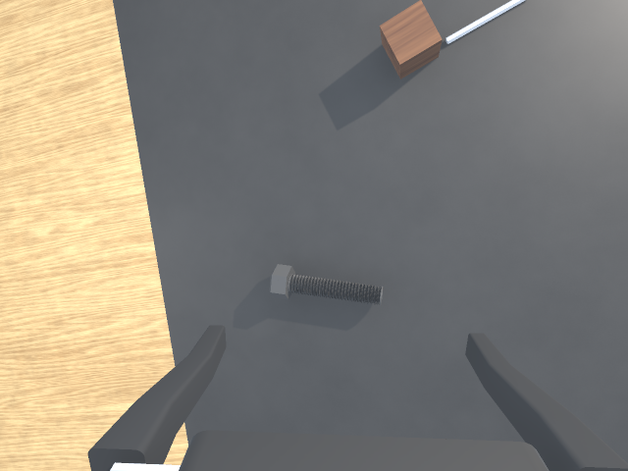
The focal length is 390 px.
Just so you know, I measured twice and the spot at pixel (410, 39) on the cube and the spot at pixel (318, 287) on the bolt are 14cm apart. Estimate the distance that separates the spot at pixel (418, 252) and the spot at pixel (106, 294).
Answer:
104.2cm
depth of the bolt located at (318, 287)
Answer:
22.8cm
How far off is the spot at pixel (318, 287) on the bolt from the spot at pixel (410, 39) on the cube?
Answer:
14cm
